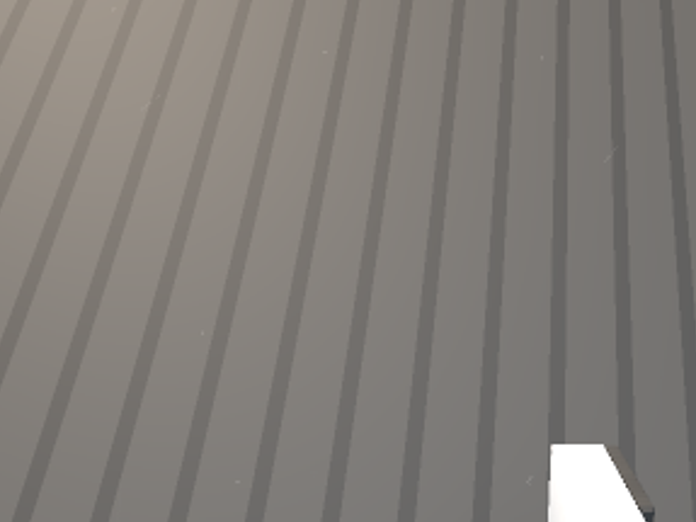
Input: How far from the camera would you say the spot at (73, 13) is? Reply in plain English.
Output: Roughly 13.7 inches from the viewpoint.
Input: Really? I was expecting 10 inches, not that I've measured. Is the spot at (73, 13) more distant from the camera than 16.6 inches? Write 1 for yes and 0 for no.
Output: 0
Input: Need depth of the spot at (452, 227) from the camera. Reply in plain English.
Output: It's roughly 11.7 inches from the lens.
